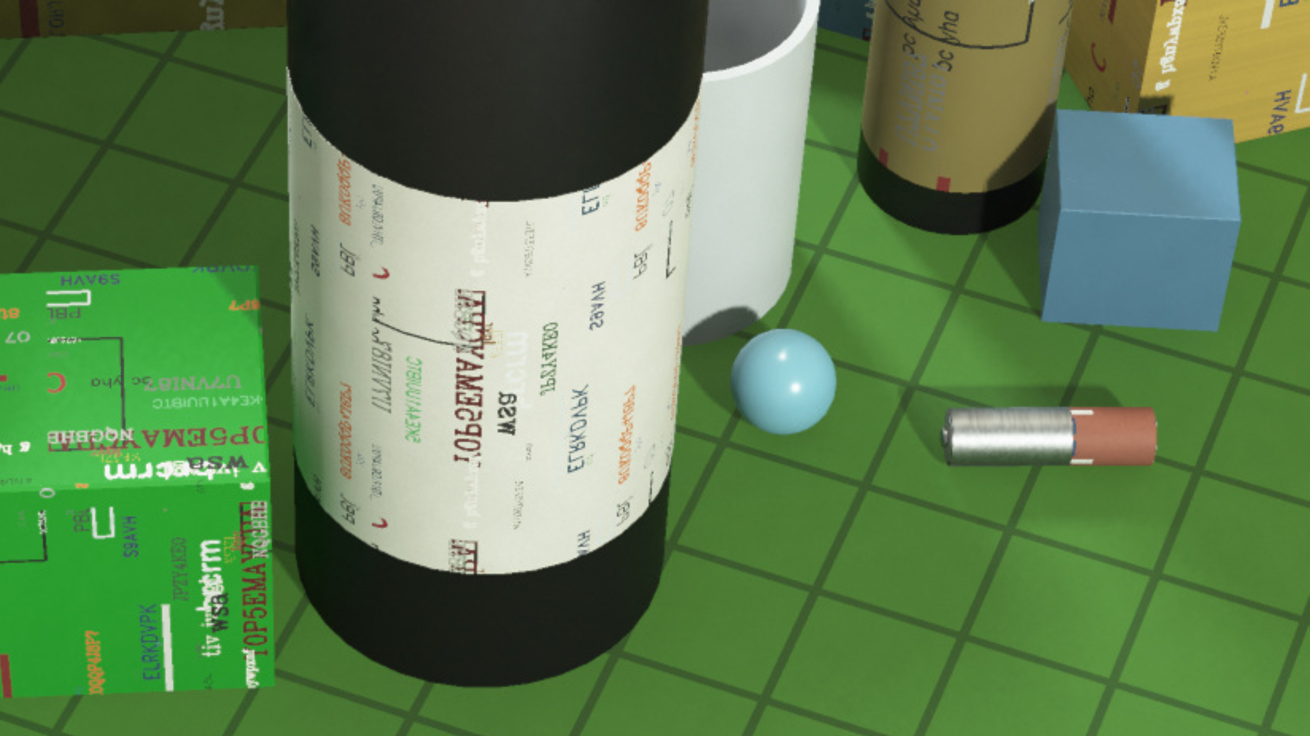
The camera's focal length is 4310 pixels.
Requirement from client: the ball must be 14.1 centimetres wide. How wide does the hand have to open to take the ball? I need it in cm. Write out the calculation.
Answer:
Distance from the camera ≈ 103.9 cm
Opposite edges: (746, 418), (819, 345)
Size in the image = sqrt((819 - 746)^2 + (418 - 345)^2) = 103 px
Real size = distance from the camera * size in the image / focal length = 103.9 * 103 / 4310 = 2.5 cm
